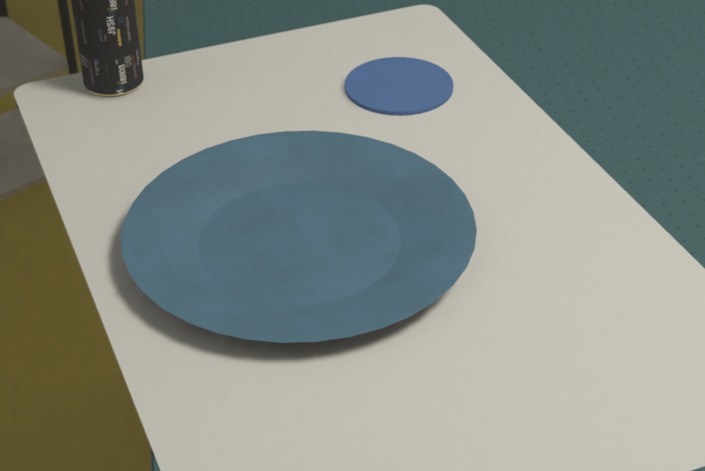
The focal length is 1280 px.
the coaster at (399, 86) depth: 1124 mm
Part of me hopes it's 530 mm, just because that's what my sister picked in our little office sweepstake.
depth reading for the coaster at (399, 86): 1124 mm
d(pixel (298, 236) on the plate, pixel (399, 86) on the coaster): 233 mm
